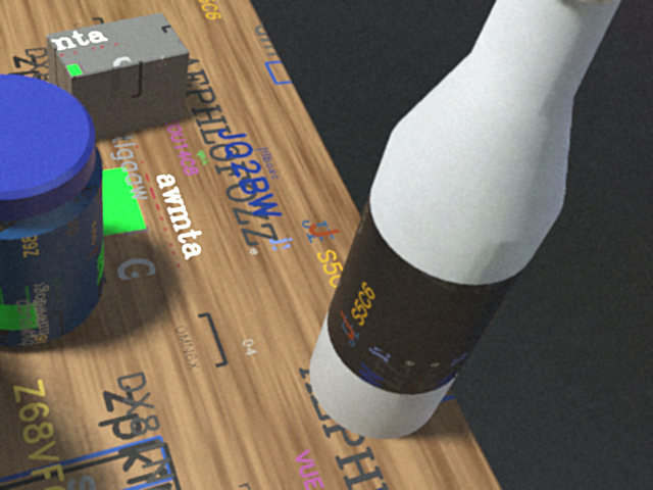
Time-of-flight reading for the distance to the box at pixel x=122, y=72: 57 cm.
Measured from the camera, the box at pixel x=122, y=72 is 57 cm away.
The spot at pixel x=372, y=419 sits 49 cm from the camera.
